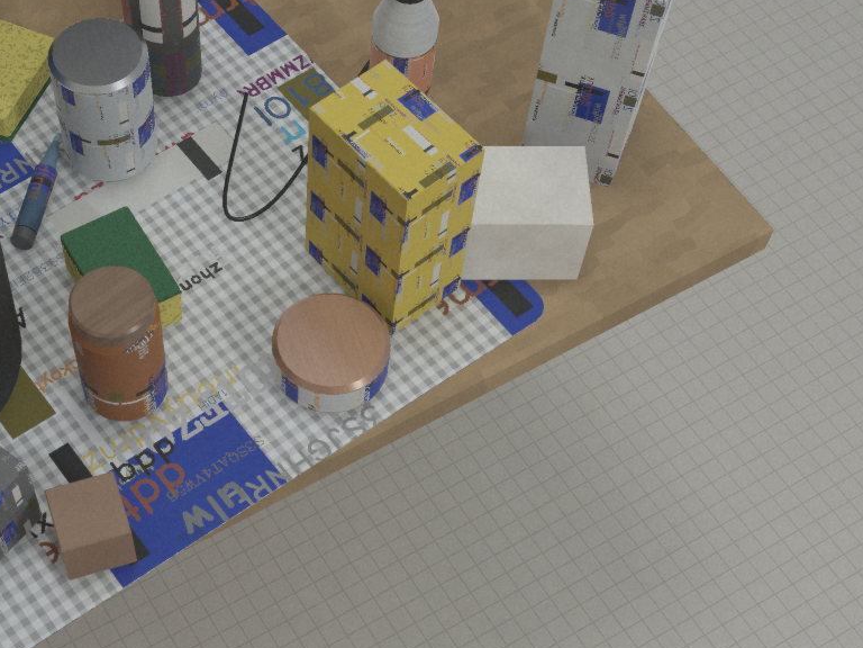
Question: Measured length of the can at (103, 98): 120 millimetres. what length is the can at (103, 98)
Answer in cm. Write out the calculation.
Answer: Real size ≈ 12.0 cm (your figure)
No estimate is needed, so the answer is 12.0 cm.
